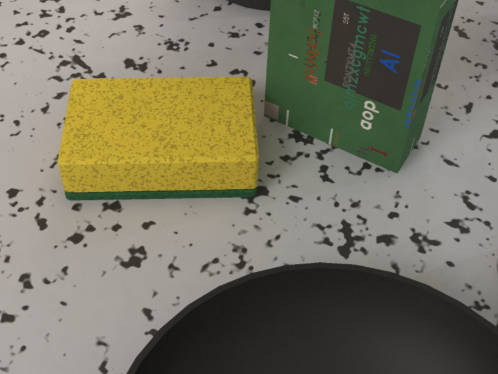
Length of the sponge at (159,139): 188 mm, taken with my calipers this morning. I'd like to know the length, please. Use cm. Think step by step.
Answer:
Real size ~ 18.8 cm (given)
Answer: 18.8 cm
